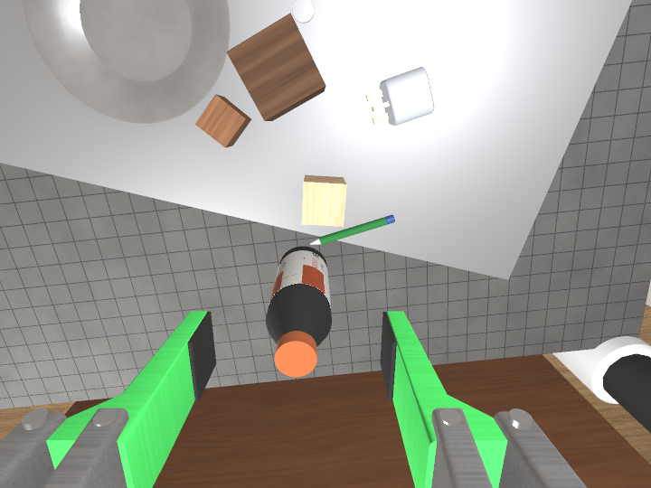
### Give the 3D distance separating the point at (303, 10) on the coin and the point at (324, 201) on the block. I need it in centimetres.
17.5 cm

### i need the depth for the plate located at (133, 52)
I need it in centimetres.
33.6 cm

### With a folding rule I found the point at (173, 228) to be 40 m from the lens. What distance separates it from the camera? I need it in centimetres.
It looks closer to 39.5 cm, so I'd double-check that 40 m.

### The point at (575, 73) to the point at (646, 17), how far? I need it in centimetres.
7.5 cm

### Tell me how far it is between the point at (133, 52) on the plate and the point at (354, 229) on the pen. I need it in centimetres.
27.2 cm

